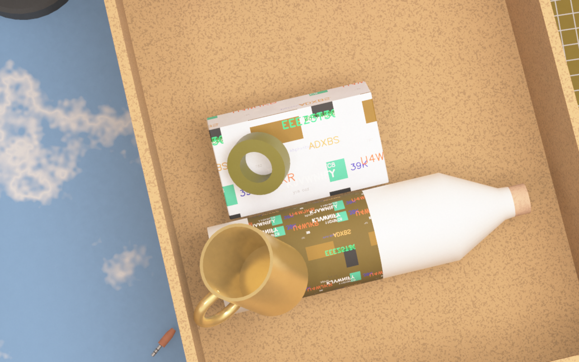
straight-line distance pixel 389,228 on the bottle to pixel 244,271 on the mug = 0.14 m
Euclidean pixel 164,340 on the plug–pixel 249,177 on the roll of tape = 0.19 m
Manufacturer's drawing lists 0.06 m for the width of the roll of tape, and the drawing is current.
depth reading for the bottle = 1.73 m
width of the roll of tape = 0.06 m
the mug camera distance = 1.72 m
